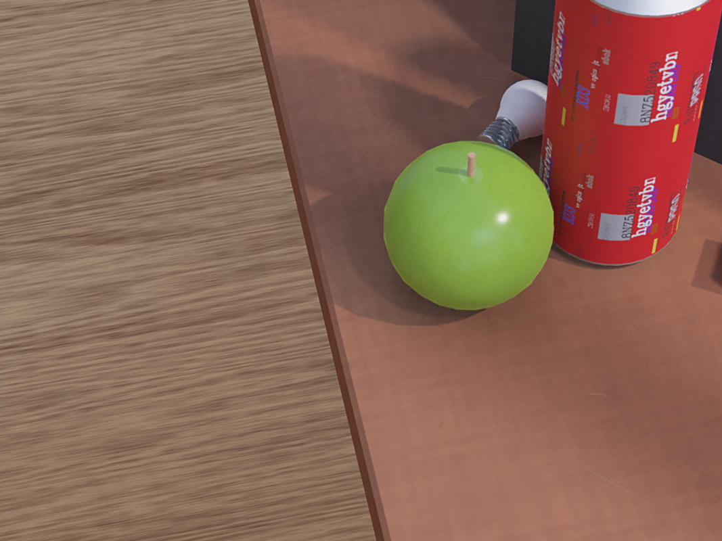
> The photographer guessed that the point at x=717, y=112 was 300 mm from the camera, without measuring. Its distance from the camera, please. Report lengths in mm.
Estimated at 653 mm.
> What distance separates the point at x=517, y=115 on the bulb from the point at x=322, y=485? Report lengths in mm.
Approximately 841 mm.
